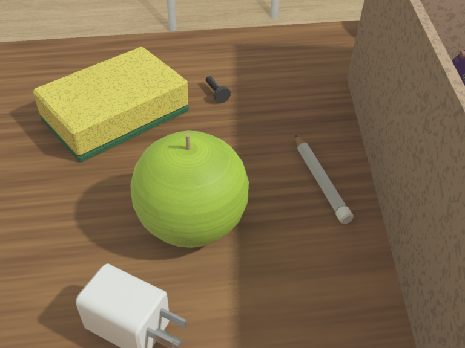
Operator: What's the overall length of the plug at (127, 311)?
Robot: 2.3 inches, roughly.
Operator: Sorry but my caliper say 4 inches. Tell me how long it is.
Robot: You said it's 4 inches.
